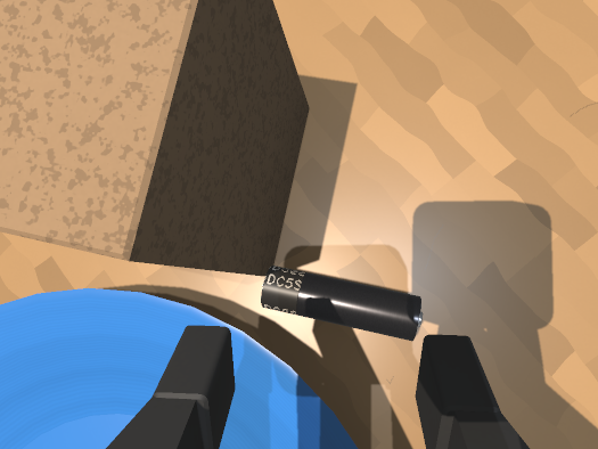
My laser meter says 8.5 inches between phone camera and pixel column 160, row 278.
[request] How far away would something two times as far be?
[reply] 17 inches.
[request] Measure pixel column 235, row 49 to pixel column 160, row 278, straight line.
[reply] 5.2 inches.
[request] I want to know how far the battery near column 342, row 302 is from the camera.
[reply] 7.2 inches.
